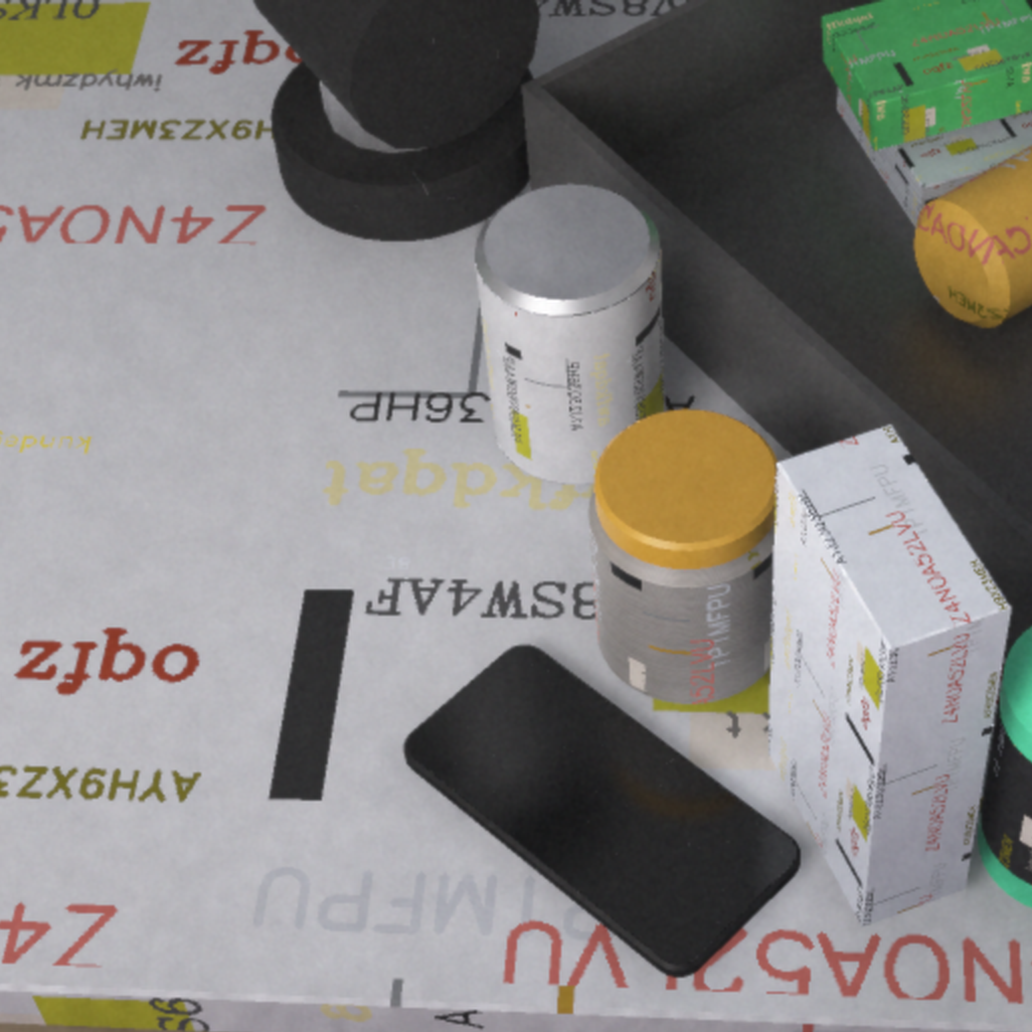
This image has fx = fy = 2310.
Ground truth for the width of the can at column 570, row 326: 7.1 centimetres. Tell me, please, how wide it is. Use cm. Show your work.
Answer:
Actual size ≈ 7.1 cm, as given
No estimate is needed, so the answer is 7.1 cm.
